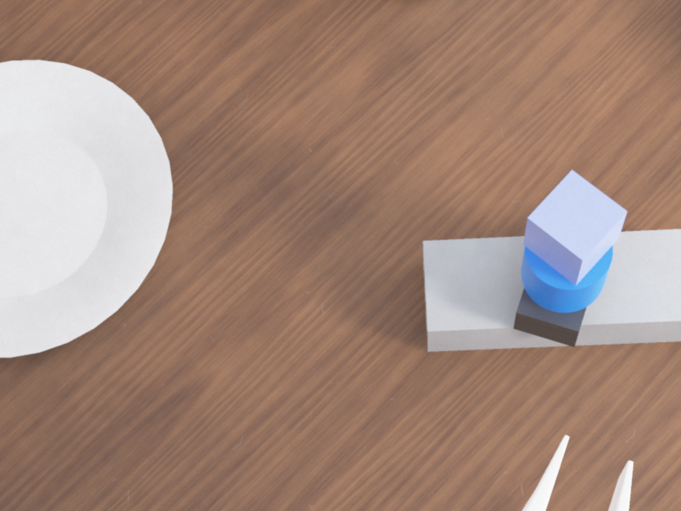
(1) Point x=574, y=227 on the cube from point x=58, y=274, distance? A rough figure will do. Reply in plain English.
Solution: About 13 inches, straight-line.
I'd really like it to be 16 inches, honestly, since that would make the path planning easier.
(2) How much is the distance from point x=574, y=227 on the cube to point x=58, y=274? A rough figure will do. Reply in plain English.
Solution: ~13 inches
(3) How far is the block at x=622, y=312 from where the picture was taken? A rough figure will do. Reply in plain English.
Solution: The block at x=622, y=312 sits about 31 inches away.
